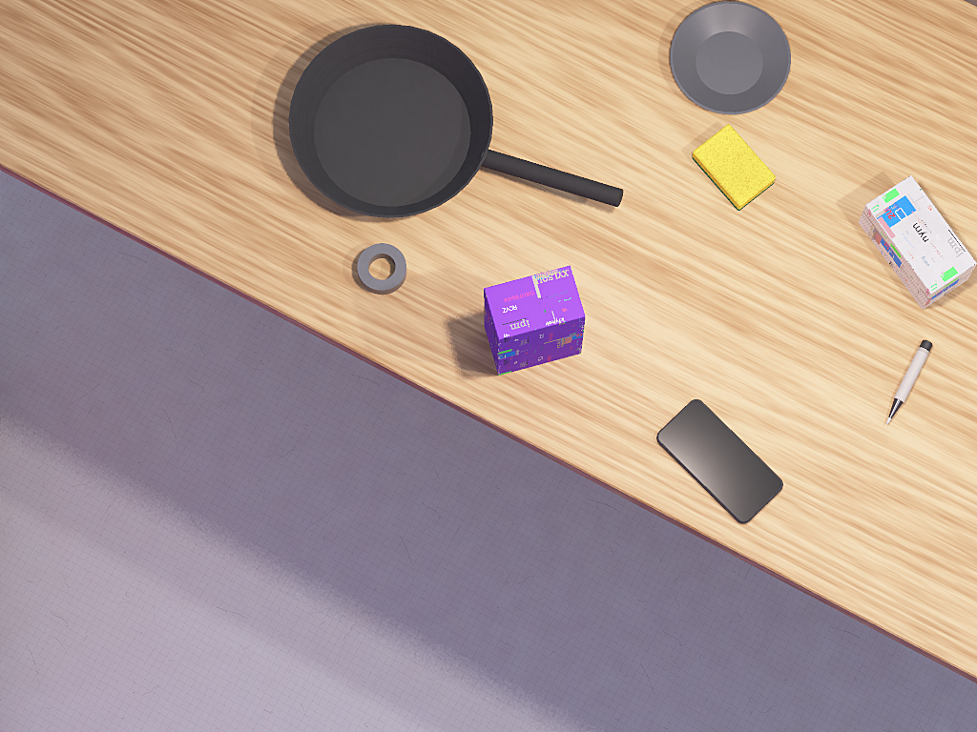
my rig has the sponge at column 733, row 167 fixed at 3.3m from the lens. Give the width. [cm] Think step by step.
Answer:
Depth = 330.0 cm (given)
Endpoints: (715, 183), (752, 150)
Size in pixels = √((752 − 715)² + (183 − 150)²) = 50 px
Focal length ≈ 2810 px
Real size = depth × size in pixels ÷ focal length = 330.0 × 50 ÷ 2810 = 5.9 cm
